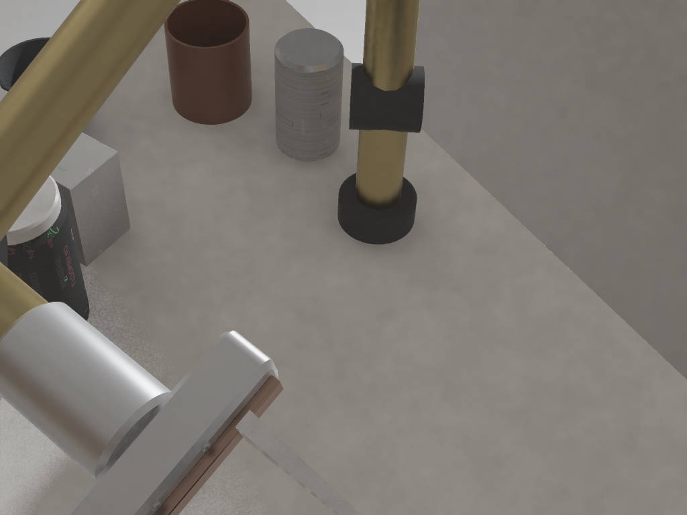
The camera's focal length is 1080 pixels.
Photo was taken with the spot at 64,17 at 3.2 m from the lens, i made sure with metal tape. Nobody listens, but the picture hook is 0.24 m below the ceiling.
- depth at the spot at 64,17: 3.2 m
